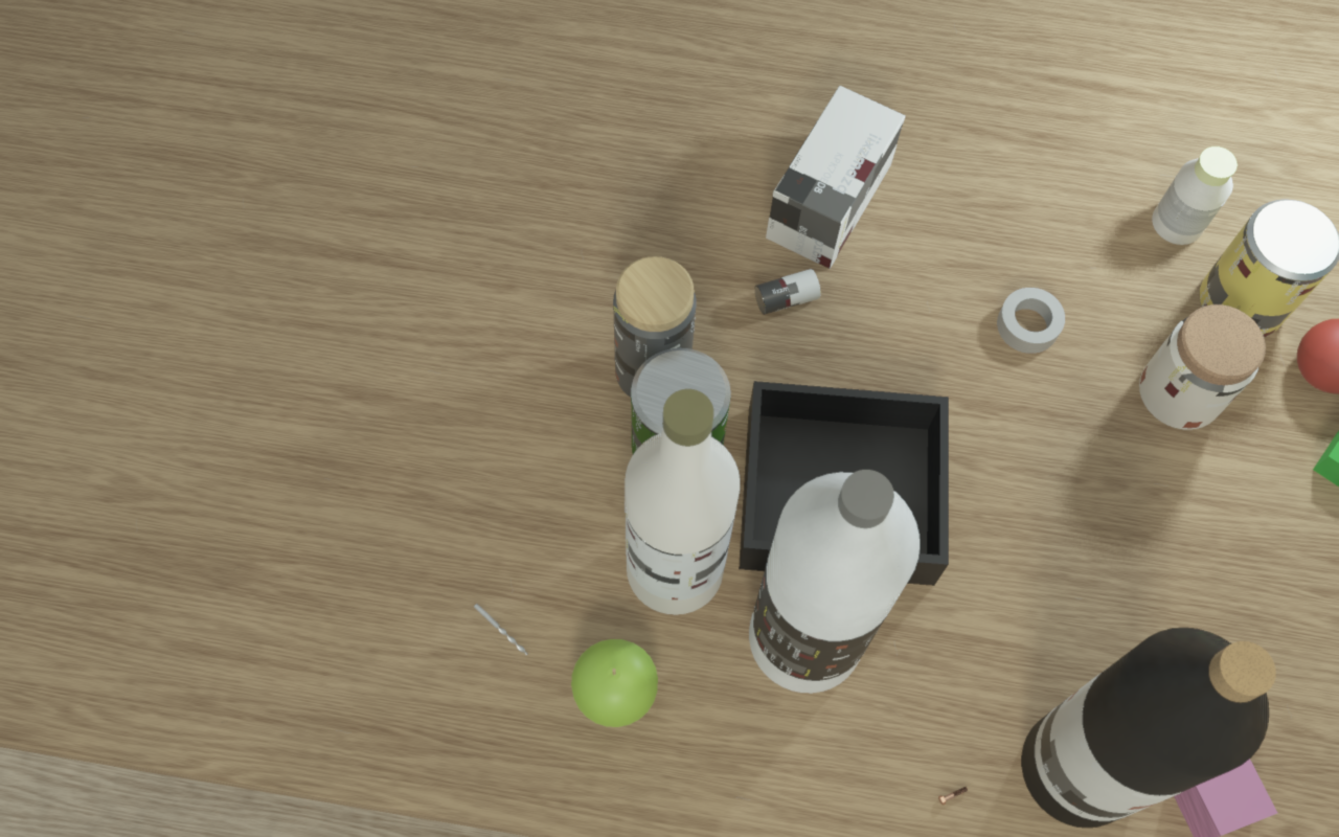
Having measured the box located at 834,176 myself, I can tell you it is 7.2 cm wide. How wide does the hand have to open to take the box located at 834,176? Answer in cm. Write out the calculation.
Real size ≈ 7.2 cm (your figure)
No estimate is needed, so the answer is 7.2 cm.
